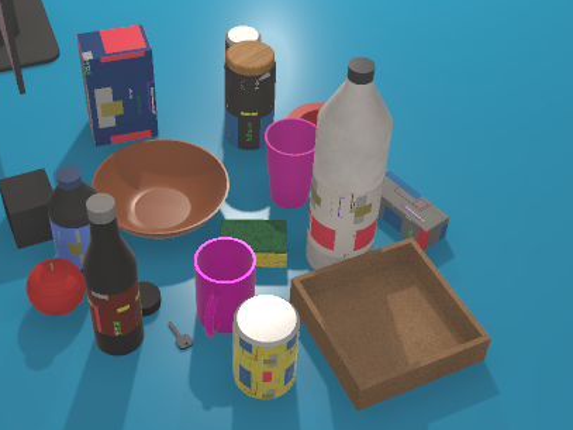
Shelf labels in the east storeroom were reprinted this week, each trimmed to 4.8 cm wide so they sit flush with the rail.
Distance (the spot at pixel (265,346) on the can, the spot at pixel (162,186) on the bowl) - 39.3 cm
